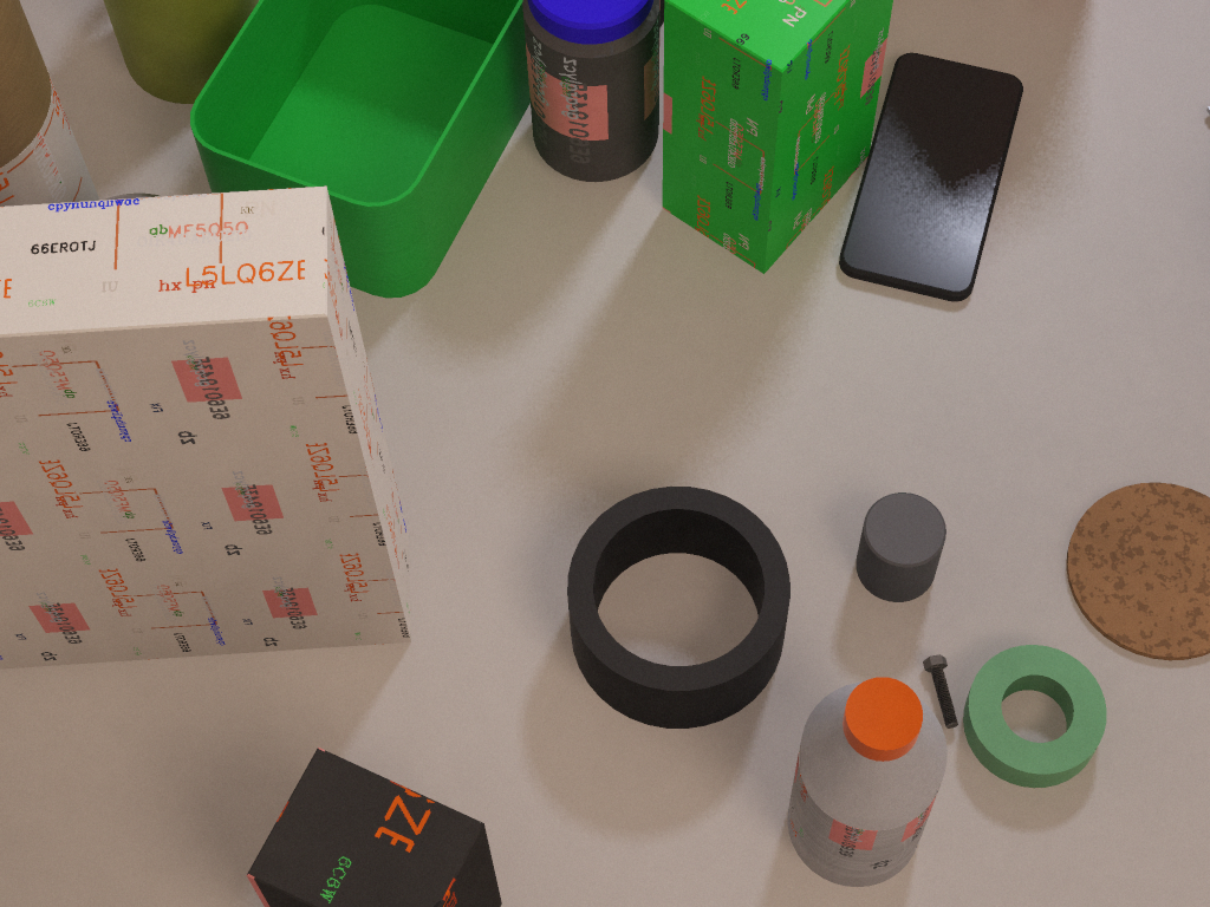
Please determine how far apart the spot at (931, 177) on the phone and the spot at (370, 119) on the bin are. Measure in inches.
Roughly 11.5 in.

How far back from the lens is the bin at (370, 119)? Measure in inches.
Roughly 44.8 in.

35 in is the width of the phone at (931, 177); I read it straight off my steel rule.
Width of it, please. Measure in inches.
That 35 in doesn't fit this picture. I'd estimate 2.7 in.

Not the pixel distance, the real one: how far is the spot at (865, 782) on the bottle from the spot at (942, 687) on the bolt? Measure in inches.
Roughly 5.5 in.

